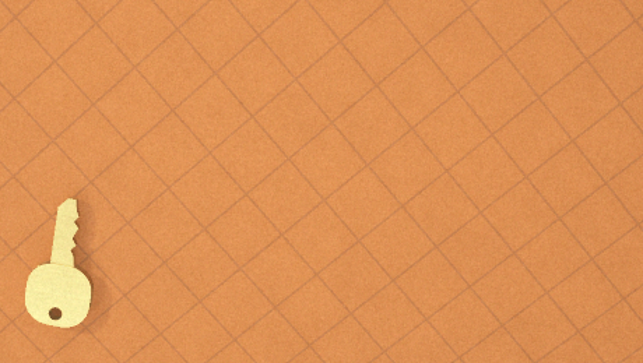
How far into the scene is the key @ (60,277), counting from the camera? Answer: 19.9 cm.
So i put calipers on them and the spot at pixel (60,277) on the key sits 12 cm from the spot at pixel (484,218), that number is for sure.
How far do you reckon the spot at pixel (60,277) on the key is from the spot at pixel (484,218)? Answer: 12 cm.
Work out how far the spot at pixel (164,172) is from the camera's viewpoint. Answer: 19.8 cm.
